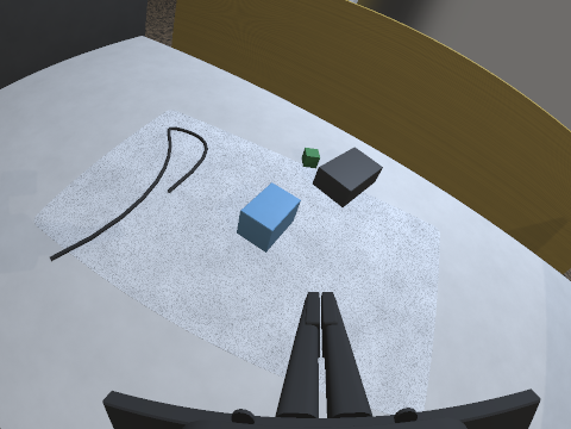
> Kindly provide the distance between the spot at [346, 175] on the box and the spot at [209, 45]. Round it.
75 cm
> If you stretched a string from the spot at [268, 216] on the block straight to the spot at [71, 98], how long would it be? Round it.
56 cm
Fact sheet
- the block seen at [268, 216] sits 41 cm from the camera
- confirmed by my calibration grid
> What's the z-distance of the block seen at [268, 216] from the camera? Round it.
41 cm
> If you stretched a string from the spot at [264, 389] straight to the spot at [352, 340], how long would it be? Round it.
13 cm
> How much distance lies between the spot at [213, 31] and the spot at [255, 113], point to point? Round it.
49 cm
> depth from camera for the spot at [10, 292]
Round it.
29 cm
